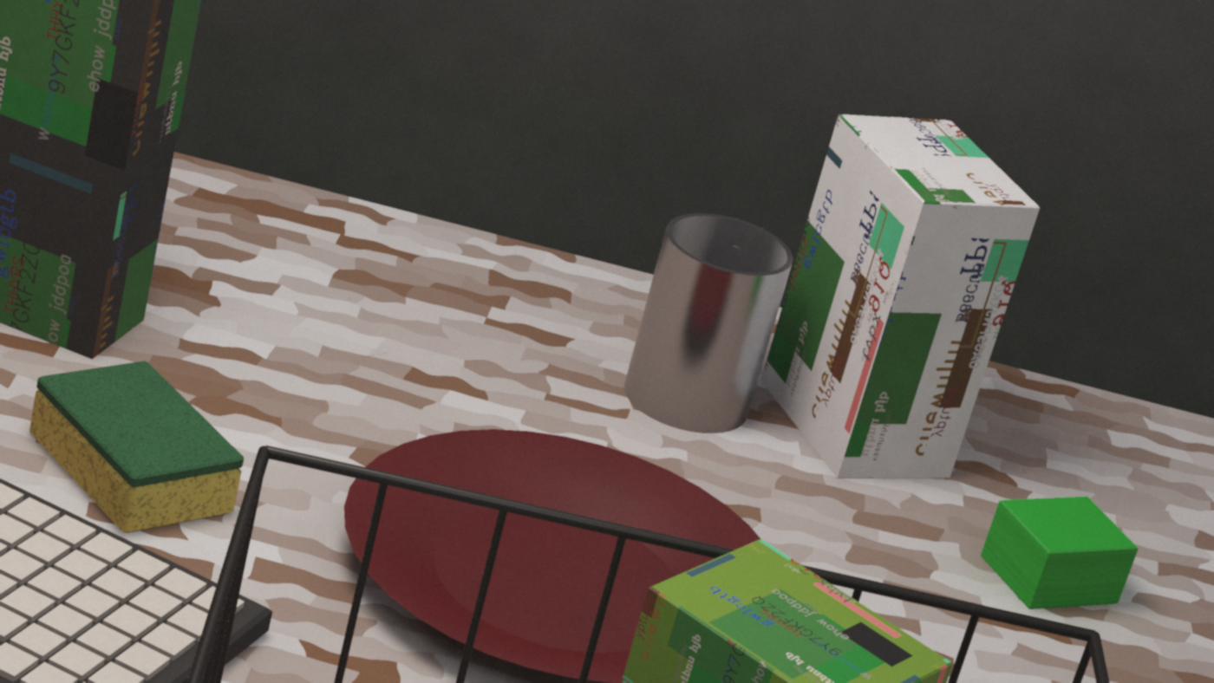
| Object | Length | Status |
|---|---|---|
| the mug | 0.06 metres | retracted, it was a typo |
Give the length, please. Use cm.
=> 11
